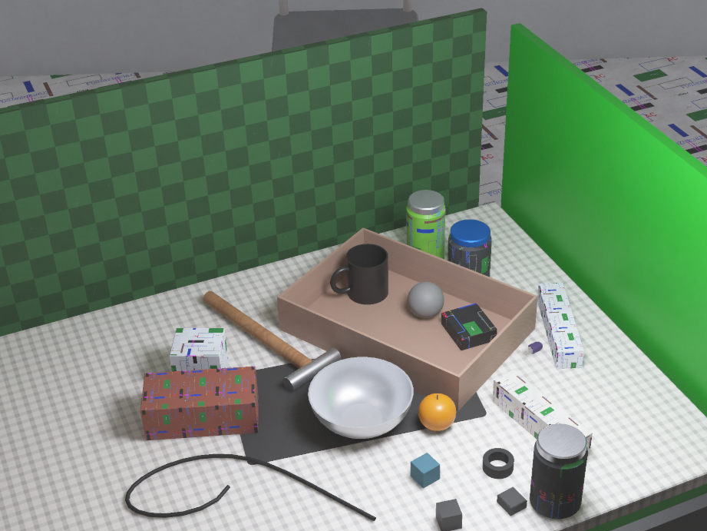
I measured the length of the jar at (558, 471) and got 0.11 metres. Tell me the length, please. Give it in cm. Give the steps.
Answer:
Physical size = 11.0 cm (given)
So the length is 11.0 cm.
